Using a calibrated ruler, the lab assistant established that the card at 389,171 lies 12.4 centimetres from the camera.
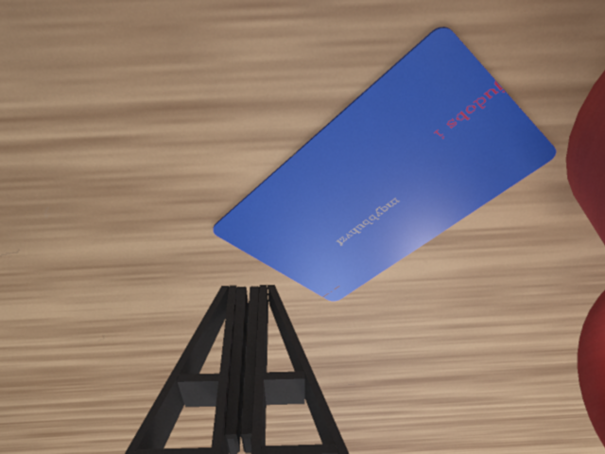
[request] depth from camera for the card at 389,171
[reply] Based on your figure, 12.4 centimetres.
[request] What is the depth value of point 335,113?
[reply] It's 11.3 centimetres away.
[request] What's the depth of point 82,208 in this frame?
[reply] The depth is 12.8 centimetres.
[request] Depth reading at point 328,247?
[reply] That's 14.1 centimetres.
